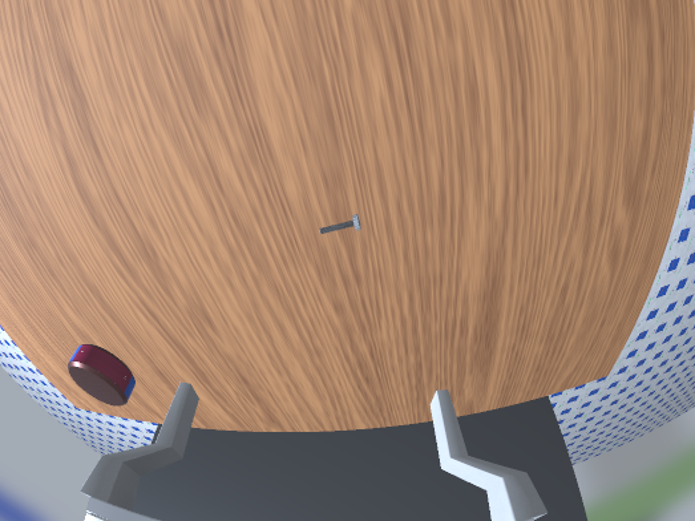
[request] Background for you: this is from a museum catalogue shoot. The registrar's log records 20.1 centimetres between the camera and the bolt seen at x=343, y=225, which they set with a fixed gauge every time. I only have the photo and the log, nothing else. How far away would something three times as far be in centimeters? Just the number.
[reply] 60.3
